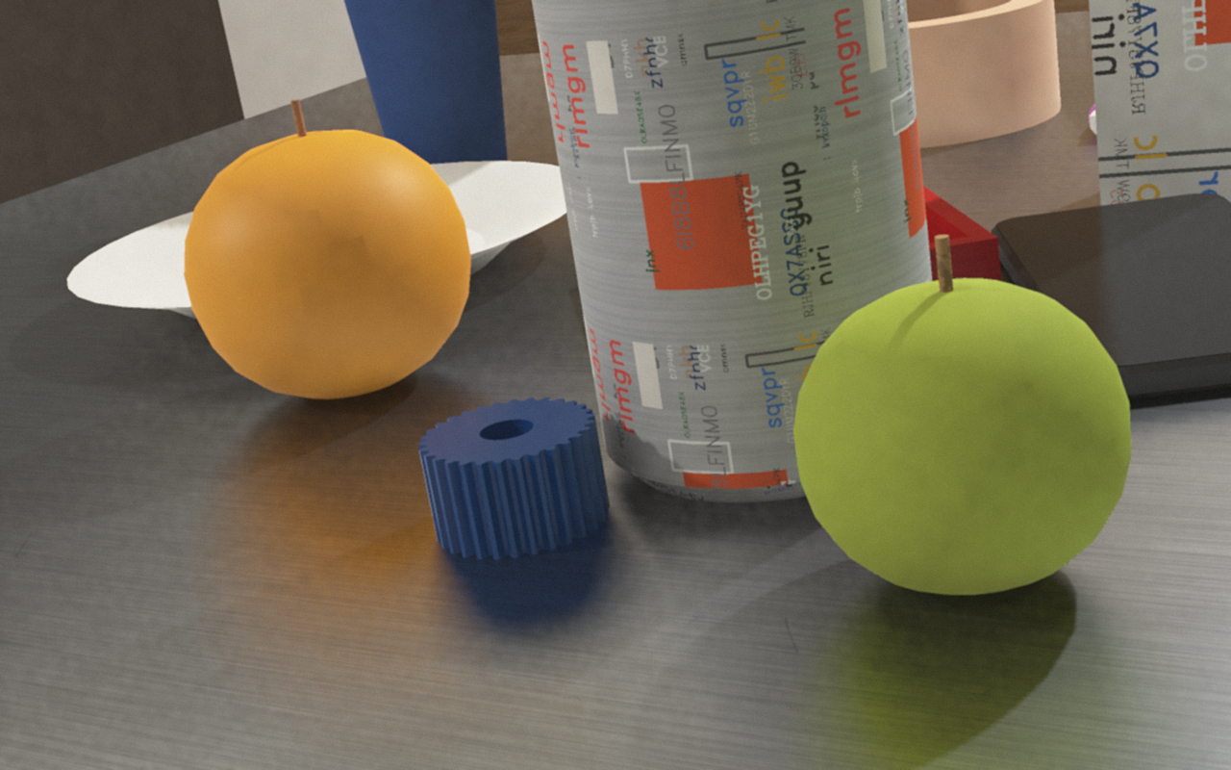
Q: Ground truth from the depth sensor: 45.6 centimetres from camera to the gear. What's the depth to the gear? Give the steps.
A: Depth = 45.6 cm (given)
There's nothing to calculate: the depth is 45.6 cm.
